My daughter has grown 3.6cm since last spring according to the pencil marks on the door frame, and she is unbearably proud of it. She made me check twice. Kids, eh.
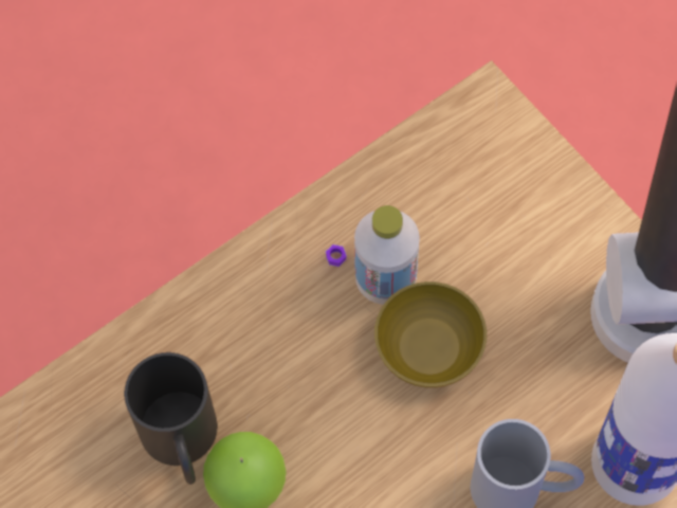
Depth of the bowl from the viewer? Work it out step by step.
Real span ~ 11.1 cm
Edge pixels: (374, 334), (486, 334)
Apparent span = 486 - 374 = 112 px
Focal length ~ 1610 px
Distance from the camera = focal length * real span / apparent span = 1610 * 11.1 / 112 = 159.6 cm
